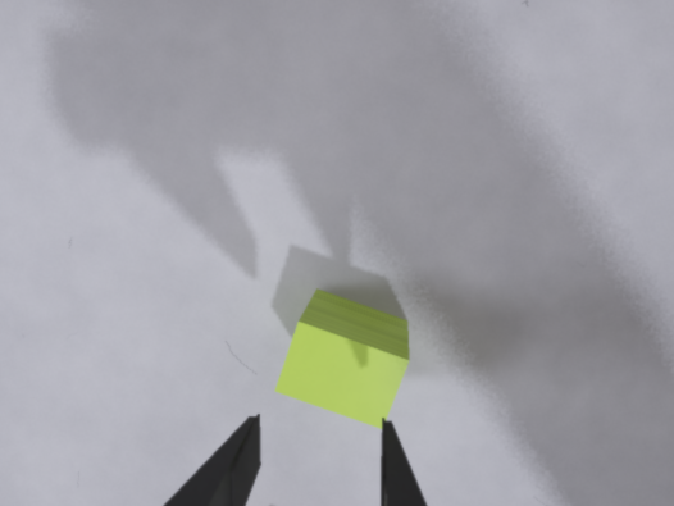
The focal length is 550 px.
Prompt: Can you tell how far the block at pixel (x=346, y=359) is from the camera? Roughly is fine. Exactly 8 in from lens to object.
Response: 8 in

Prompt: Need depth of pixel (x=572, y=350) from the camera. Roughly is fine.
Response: 9 in

